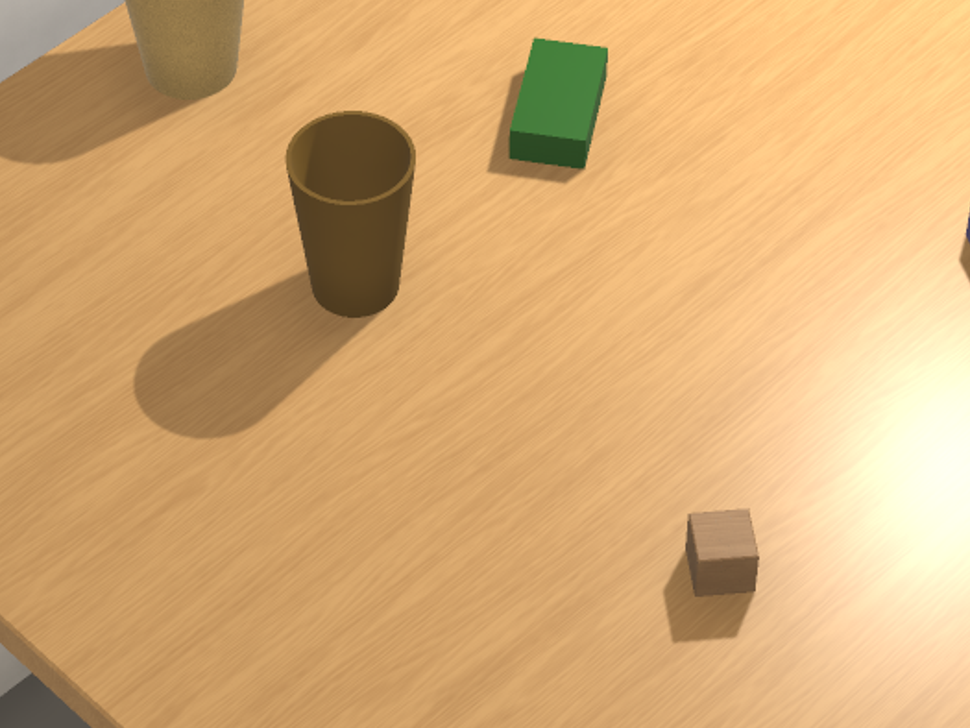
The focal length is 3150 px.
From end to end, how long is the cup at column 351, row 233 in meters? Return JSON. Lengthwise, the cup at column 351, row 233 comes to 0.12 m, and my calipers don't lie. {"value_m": 0.12}
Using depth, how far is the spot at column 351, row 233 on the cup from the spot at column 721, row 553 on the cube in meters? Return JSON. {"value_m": 0.28}
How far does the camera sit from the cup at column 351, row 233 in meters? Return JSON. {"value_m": 1.76}
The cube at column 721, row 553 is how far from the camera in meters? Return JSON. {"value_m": 1.66}
